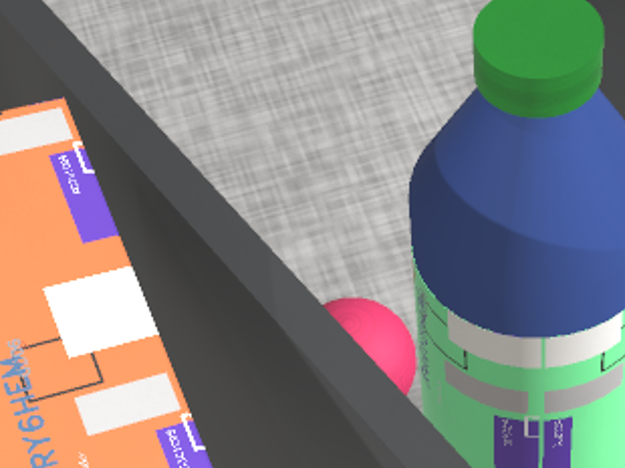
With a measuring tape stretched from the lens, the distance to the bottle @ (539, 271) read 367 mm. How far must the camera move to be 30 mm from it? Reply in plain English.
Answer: It works out to 337 mm.
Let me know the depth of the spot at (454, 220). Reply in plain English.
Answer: The camera is separated from the spot at (454, 220) by 372 mm.
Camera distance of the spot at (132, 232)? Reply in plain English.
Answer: Measured from the camera, the spot at (132, 232) is 387 mm away.
